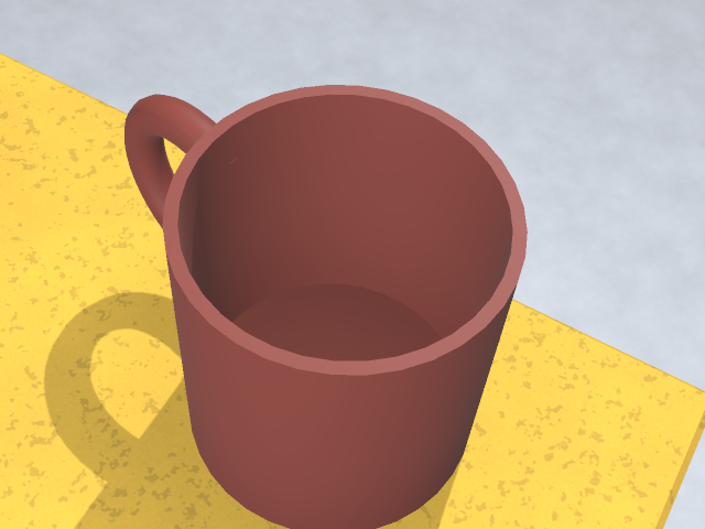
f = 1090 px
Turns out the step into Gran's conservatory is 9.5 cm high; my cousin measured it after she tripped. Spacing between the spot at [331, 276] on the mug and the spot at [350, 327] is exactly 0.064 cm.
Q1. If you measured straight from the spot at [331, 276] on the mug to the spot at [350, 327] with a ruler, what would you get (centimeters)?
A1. That 0.064 cm doesn't fit this picture. I'd estimate 1.6 cm.

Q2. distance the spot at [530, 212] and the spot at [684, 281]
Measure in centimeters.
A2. 20.4 cm

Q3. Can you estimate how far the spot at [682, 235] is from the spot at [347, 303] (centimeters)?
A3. 114.1 cm

